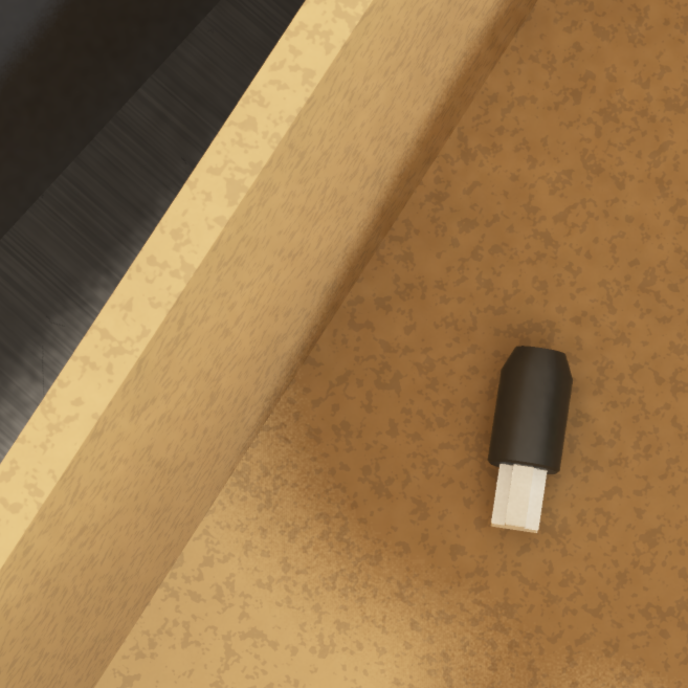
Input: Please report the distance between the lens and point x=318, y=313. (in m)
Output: 0.771
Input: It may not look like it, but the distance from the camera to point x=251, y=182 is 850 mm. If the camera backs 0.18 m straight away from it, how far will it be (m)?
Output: 1.03
